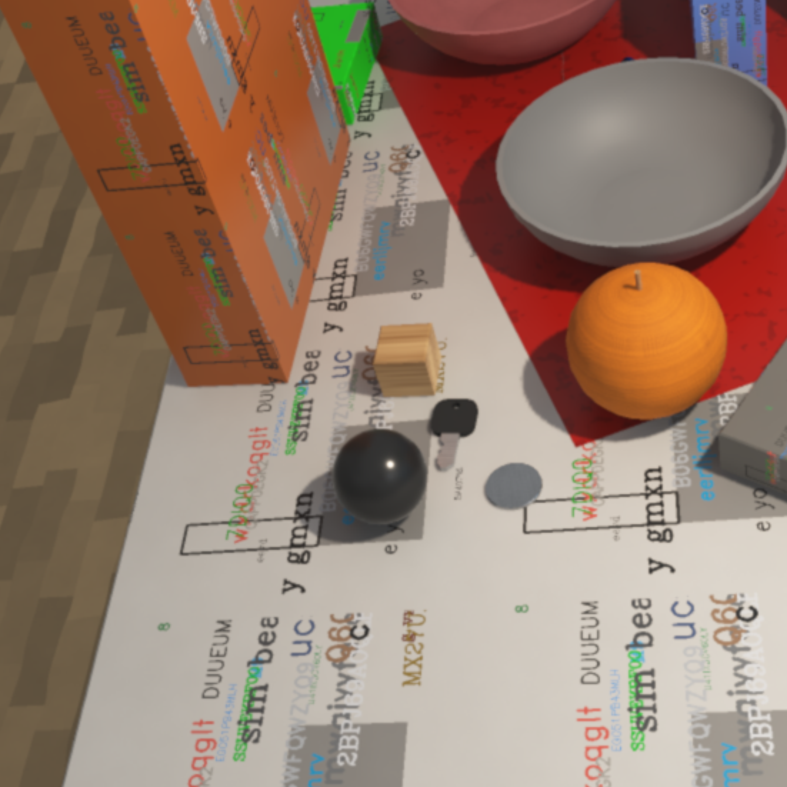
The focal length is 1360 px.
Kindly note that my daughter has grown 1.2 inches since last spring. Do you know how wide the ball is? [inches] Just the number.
1.6
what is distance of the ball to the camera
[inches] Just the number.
23.1
